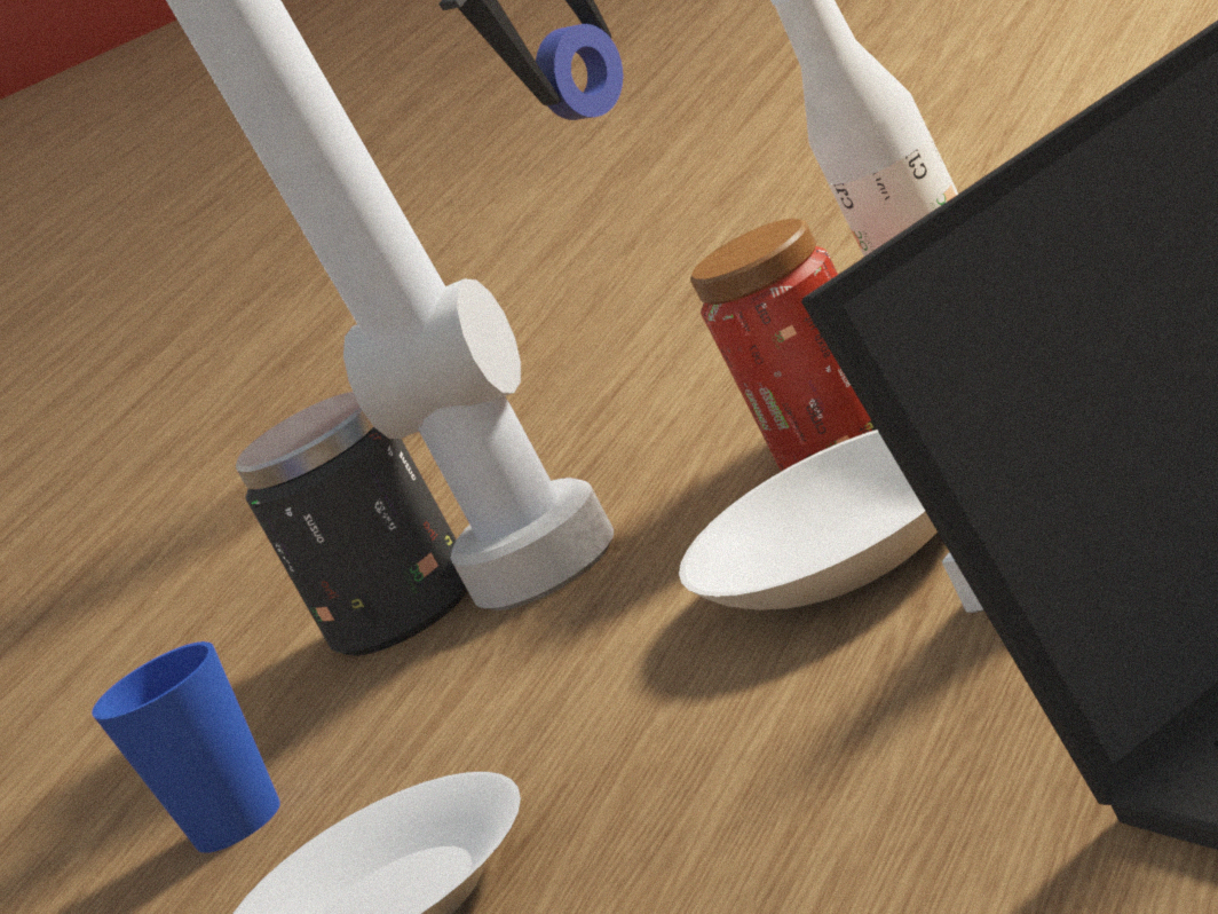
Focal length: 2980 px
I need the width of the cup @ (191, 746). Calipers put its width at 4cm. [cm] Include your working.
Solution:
True span = 4.0 cm, as given
So the width is 4.0 cm.
